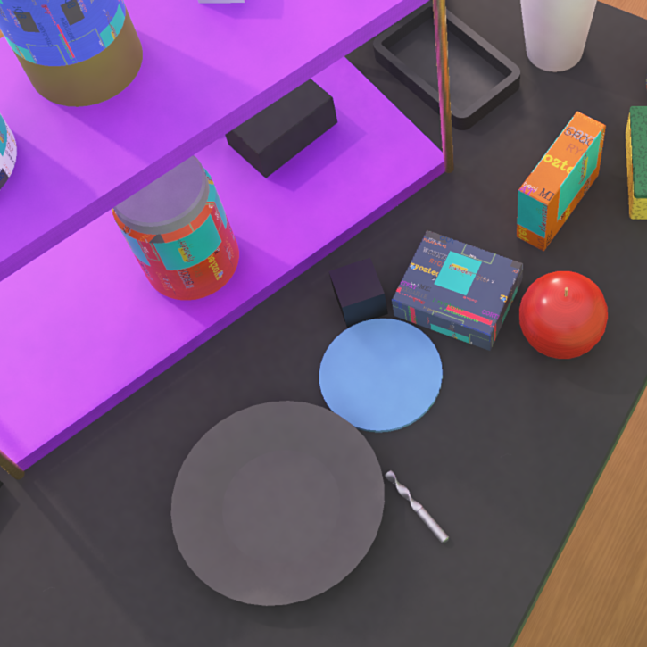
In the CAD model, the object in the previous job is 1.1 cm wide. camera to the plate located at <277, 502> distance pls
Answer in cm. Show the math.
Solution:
True span ≈ 15.6 cm
Edges: (171, 503), (383, 503)
Apparent span = 383 - 171 = 212 px
Focal length ≈ 1130 px
Distance from the camera = focal length * true span / apparent span = 1130 * 15.6 / 212 = 83.2 cm
